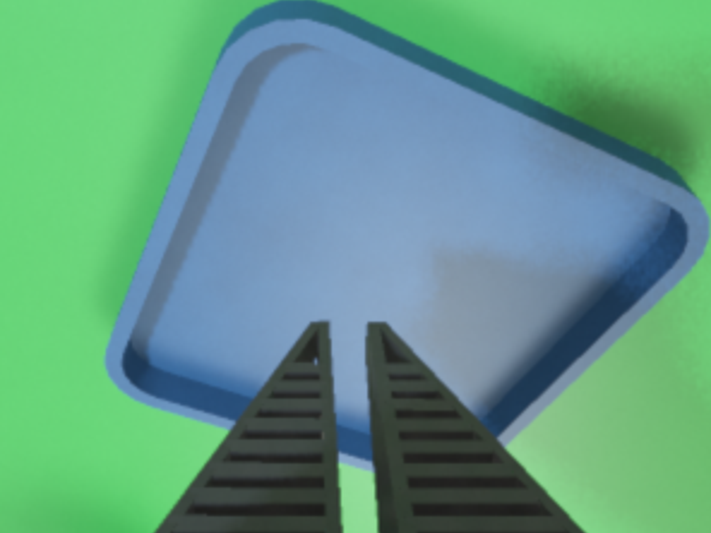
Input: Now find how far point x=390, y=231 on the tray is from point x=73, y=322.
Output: 0.133m
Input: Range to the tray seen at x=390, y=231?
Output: 0.236m
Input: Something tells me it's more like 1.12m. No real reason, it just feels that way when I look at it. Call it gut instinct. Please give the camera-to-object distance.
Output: 0.236m
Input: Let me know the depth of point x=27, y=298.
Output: 0.254m
